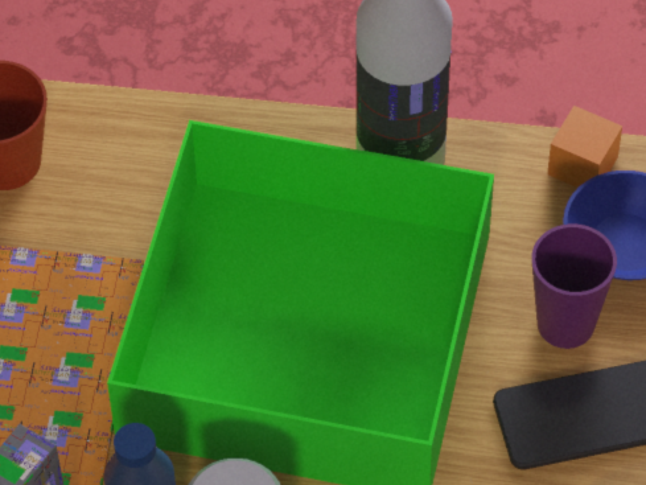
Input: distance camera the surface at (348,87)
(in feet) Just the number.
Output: 11.2
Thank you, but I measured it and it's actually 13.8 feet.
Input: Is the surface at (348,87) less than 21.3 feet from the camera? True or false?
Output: true
